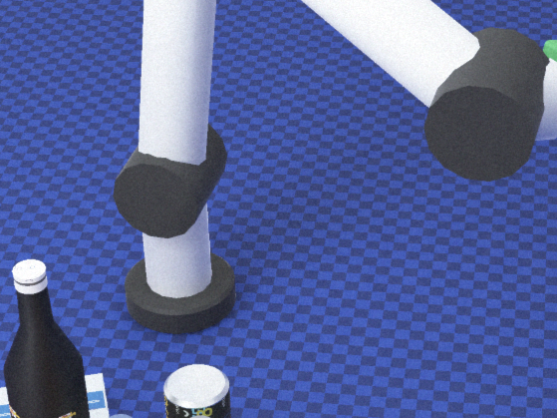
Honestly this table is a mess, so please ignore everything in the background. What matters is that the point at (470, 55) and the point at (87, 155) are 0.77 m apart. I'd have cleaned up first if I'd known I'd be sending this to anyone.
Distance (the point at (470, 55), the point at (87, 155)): 0.77 m
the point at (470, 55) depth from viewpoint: 1.32 m
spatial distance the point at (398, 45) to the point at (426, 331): 0.45 m
